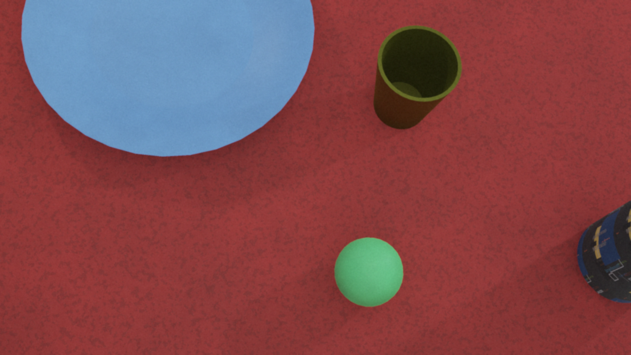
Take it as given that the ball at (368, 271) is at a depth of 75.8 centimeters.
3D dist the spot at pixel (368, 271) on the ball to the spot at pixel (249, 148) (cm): 21.5
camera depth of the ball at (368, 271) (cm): 75.8
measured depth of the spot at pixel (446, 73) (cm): 83.8
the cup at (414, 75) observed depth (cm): 89.3
